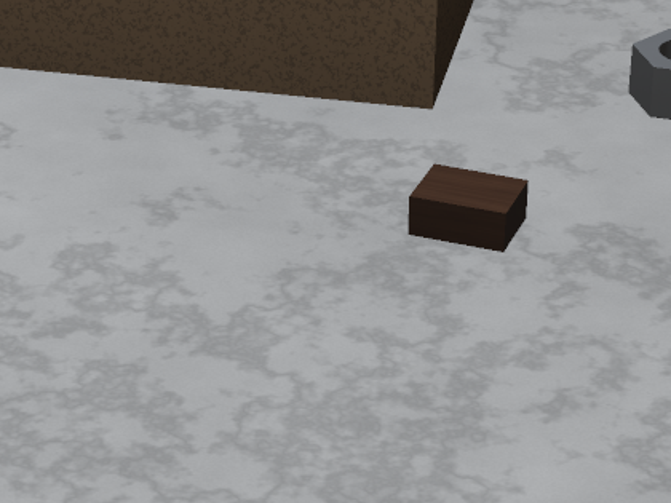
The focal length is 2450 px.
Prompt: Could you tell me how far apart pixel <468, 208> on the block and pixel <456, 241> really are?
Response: Roughly 1.2 cm.

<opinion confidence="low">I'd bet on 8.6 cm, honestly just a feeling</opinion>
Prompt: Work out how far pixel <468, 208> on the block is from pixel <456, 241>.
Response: Roughly 1.2 cm.

